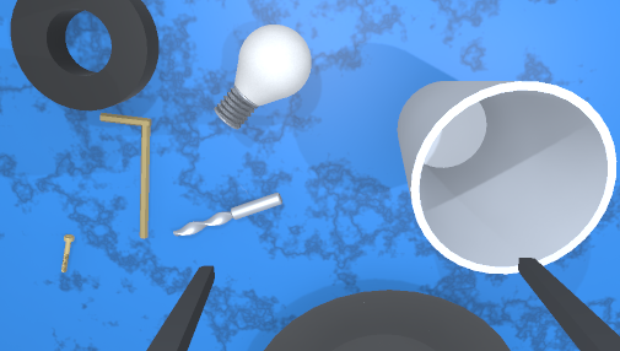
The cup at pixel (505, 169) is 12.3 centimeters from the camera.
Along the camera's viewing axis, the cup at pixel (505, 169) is 12.3 centimeters out.
